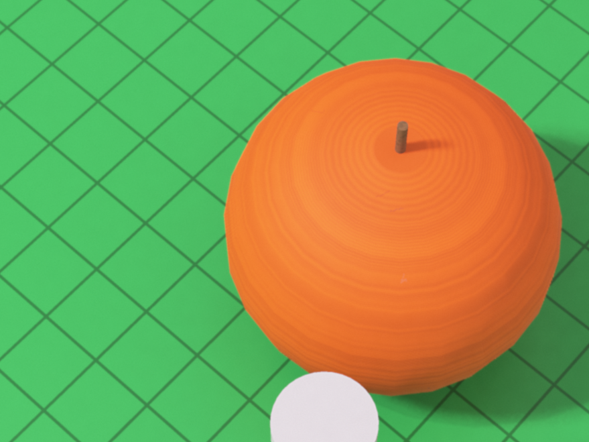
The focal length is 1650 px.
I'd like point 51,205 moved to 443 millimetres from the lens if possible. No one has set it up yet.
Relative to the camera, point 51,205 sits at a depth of 448 millimetres.
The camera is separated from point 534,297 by 384 millimetres.
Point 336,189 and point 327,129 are 16 millimetres apart.
